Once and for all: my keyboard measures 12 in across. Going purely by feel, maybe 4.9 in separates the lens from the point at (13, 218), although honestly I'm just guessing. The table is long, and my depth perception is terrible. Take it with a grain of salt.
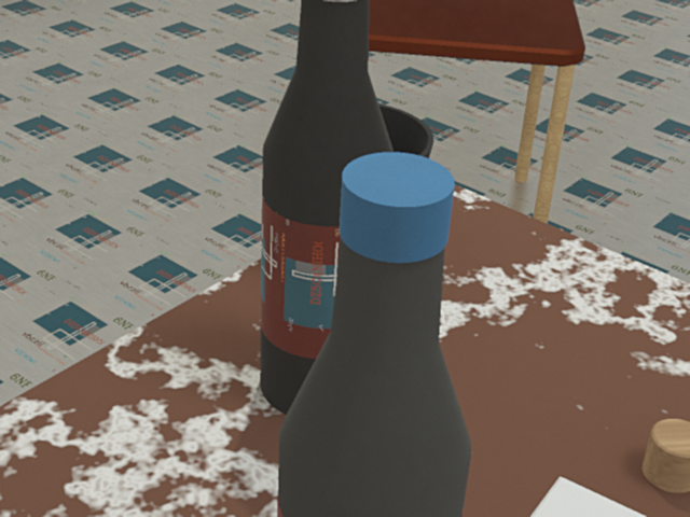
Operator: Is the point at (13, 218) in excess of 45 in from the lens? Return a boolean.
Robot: True
